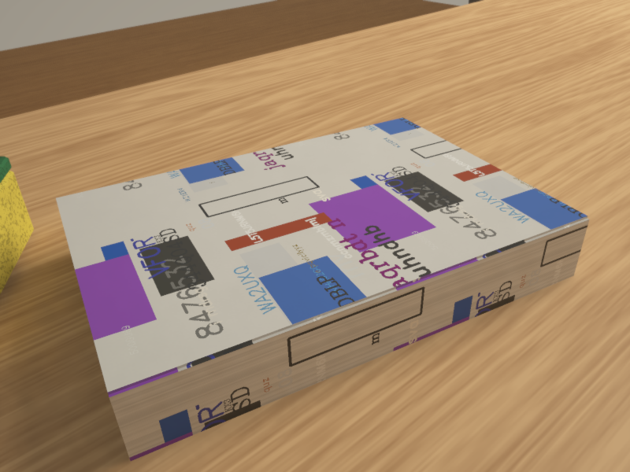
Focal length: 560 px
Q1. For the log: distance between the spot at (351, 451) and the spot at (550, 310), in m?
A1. Approx. 0.099 m

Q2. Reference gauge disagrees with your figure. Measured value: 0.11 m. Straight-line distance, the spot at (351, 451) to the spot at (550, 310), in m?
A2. 0.11 m

